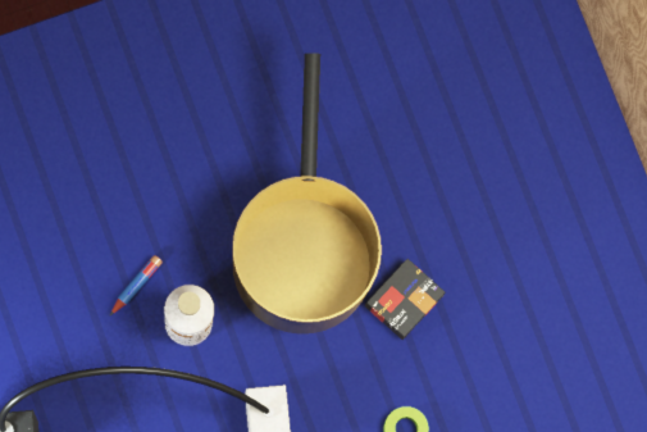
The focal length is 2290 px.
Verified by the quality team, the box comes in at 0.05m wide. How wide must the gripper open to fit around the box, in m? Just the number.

0.05

